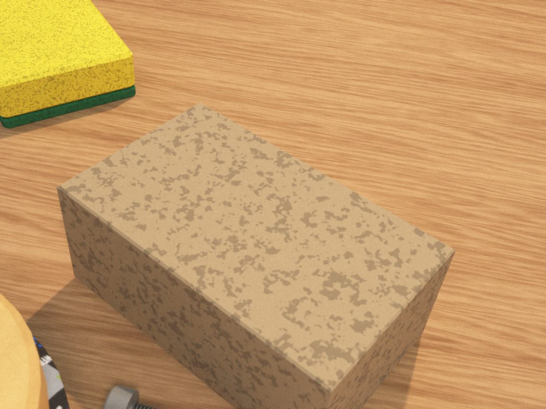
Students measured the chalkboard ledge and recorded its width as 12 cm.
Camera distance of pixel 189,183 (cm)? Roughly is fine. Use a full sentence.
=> The scene depth at pixel 189,183 is 25 cm.
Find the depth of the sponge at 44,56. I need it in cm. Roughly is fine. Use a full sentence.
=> Measured from the camera, the sponge at 44,56 is 34 cm away.
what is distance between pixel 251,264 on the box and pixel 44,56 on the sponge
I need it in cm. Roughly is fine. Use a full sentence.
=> Going straight from pixel 251,264 on the box to pixel 44,56 on the sponge covers 19 cm.
